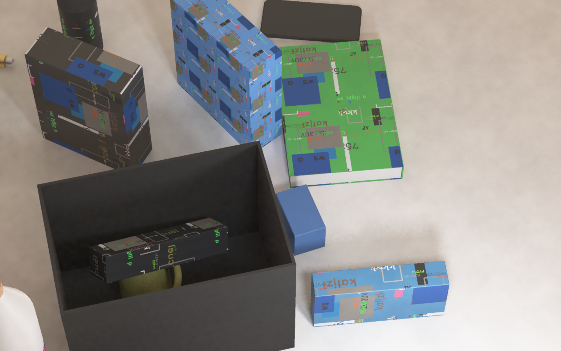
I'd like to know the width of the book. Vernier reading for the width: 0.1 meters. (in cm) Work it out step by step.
True size ≈ 10.0 cm (your figure)
Answer: 10.0 cm
